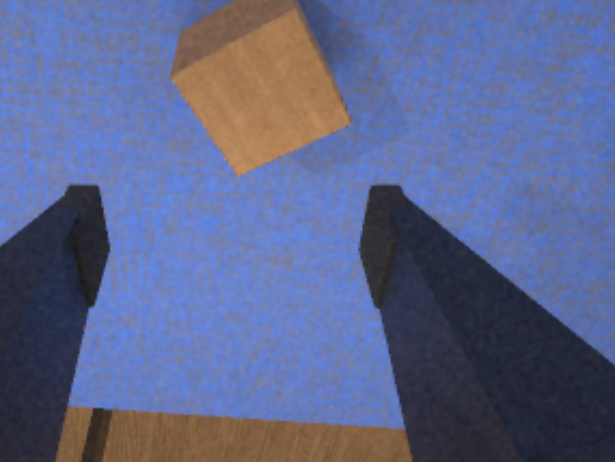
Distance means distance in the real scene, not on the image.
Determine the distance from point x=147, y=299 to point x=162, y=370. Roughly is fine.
They're about 7 cm apart.

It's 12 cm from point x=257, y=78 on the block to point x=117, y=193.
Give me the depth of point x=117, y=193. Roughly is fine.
26 cm from the camera.

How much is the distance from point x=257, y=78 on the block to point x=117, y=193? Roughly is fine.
Straight line: 12 cm.

